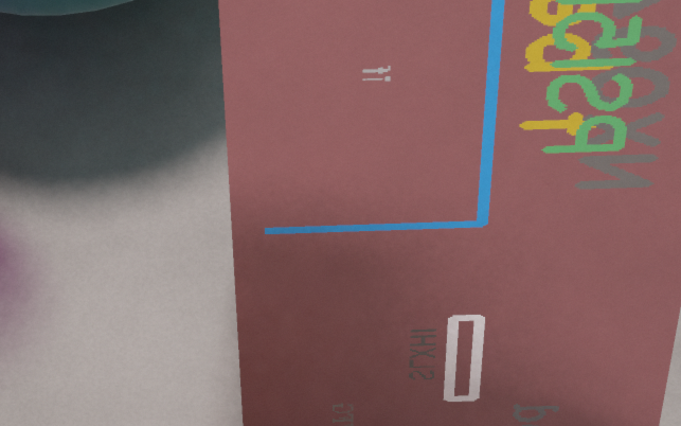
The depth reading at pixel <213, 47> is 59 centimetres.
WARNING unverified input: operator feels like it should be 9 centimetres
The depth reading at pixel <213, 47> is 59 centimetres.
